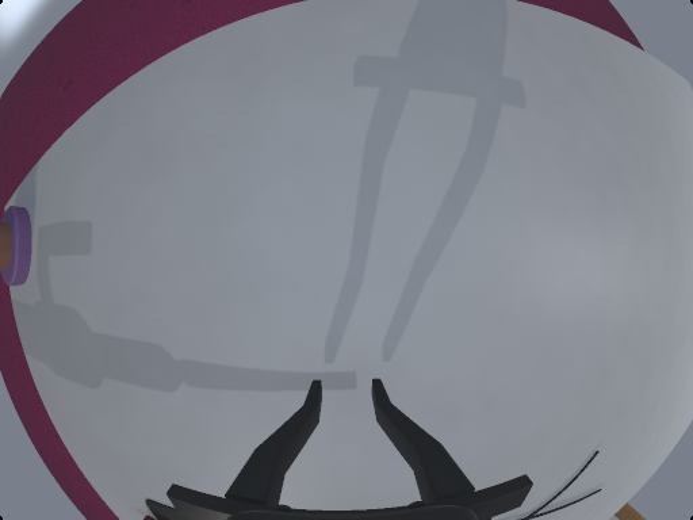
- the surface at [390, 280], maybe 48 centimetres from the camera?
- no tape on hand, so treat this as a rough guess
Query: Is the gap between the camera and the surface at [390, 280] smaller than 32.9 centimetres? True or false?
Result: true
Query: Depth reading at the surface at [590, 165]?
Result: 14.3 centimetres
